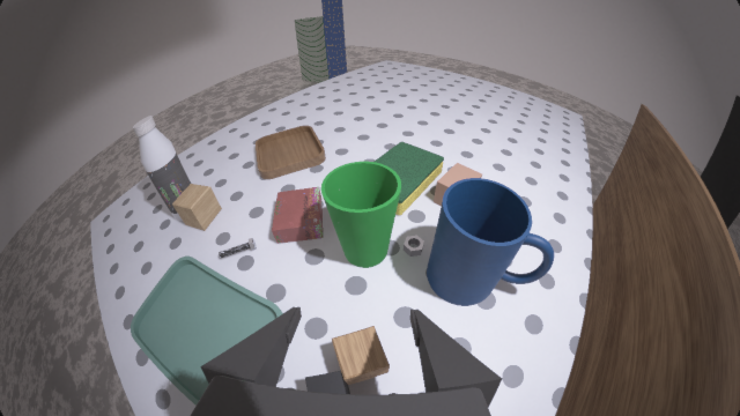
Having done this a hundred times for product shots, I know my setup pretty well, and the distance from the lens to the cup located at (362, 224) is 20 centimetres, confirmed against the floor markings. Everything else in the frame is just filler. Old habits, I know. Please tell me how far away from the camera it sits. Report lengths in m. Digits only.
0.2
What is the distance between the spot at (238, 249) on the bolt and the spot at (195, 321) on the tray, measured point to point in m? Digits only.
0.096
